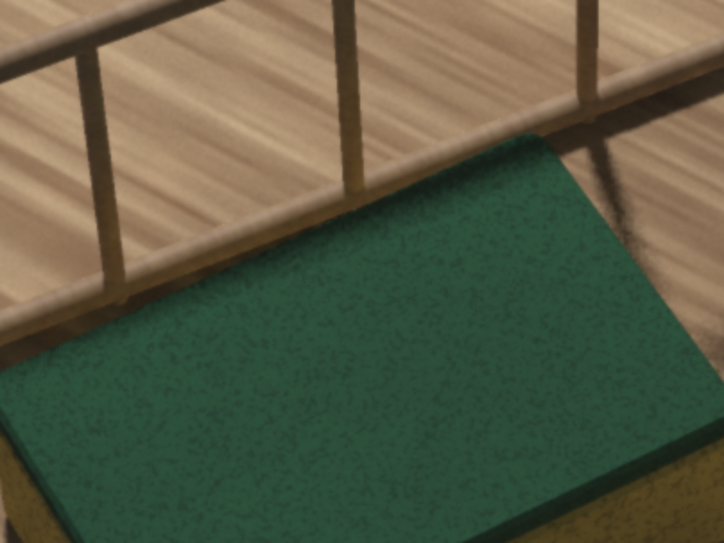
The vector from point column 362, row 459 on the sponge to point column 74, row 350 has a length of 2.2 in.
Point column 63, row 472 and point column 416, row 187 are 3.3 in apart.
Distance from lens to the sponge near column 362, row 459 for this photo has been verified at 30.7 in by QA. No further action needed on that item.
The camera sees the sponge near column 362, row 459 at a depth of 30.7 in.
